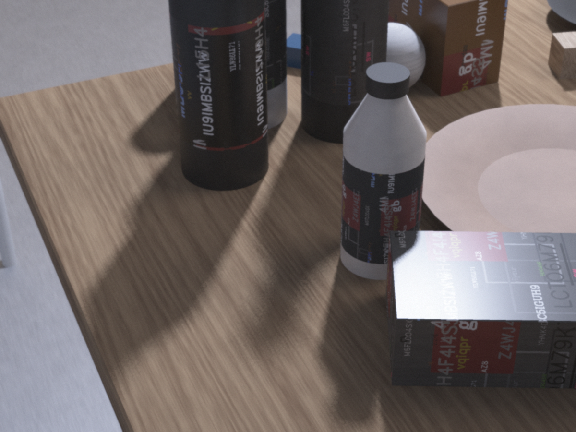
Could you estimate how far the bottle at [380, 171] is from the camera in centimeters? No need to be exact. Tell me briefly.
The bottle at [380, 171] sits 74 cm from the camera.
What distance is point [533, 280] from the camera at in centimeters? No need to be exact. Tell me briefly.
The distance from the camera to point [533, 280] is 70 cm.
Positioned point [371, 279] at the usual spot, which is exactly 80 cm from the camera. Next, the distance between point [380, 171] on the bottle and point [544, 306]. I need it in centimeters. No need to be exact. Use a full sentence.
Measured point to point, point [380, 171] on the bottle and point [544, 306] are 15 cm apart.
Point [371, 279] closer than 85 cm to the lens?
Yes.
